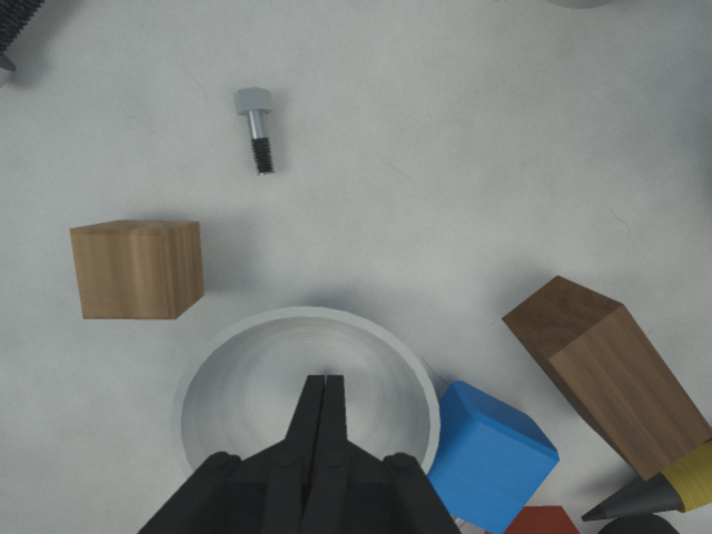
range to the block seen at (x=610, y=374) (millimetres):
103
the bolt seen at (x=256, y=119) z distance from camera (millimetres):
106
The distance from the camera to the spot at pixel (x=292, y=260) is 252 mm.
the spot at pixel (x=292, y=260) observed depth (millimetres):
252
